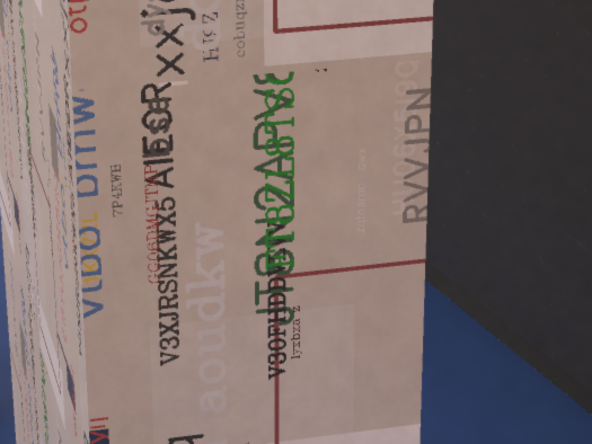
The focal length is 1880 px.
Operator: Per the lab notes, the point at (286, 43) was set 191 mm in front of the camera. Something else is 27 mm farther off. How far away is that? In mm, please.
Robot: 218 mm.
